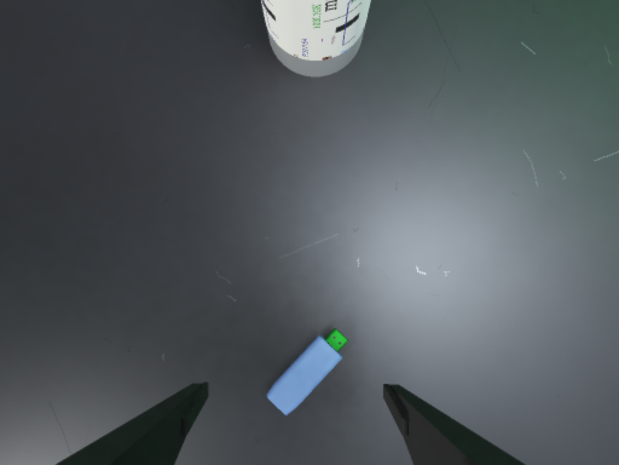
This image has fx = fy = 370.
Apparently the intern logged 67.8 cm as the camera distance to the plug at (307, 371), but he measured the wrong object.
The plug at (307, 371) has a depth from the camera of 16.1 cm.
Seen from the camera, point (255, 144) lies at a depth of 17.3 cm.
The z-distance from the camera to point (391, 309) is 16.8 cm.
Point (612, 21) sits 17.3 cm from the camera.
